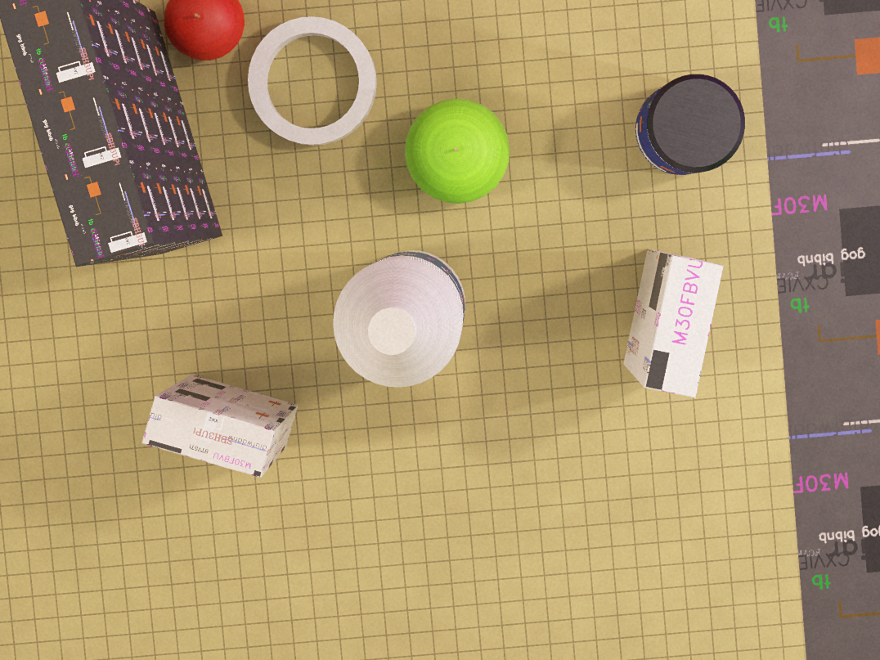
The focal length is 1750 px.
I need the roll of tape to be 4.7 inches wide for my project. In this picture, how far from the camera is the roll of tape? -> 54.8 inches
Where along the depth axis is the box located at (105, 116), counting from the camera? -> 44.1 inches
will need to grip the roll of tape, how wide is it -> 4 inches
